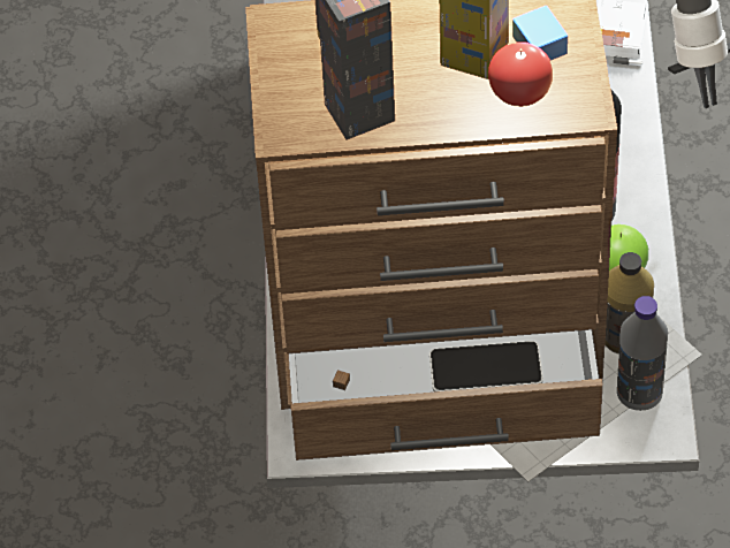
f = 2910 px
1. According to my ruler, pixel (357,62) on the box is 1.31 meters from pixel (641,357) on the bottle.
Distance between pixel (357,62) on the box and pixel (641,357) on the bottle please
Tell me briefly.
It comes to 1.31 meters.
